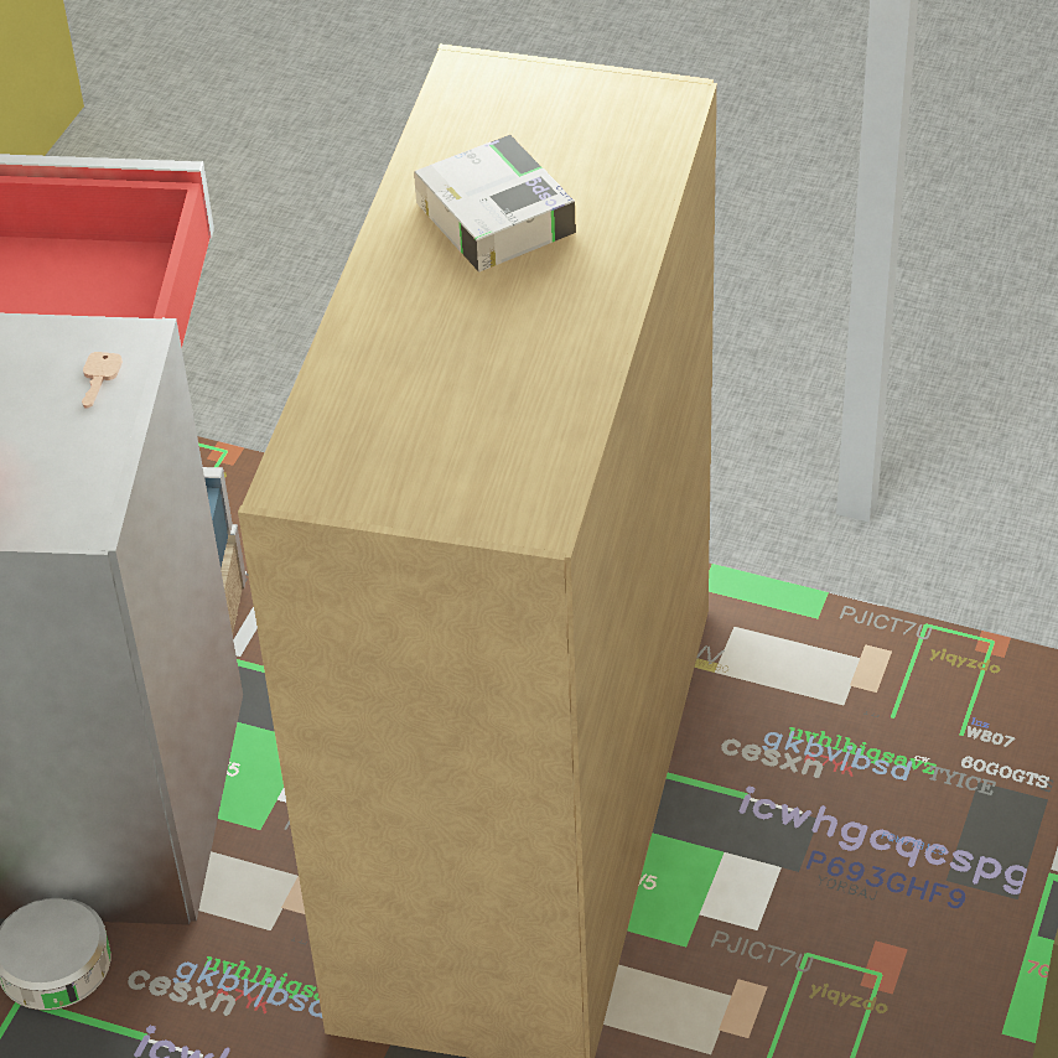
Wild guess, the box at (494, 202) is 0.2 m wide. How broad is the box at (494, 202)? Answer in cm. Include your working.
Depth ~ 180.0 cm
Edges: (438, 225), (552, 178)
Apparent size = sqrt((552 - 438)**2 + (225 - 178)**2) = 123 px
Focal length ~ 2700 px
Physical size = depth * apparent size / focal length = 180.0 * 123 / 2700 = 8.2 cm
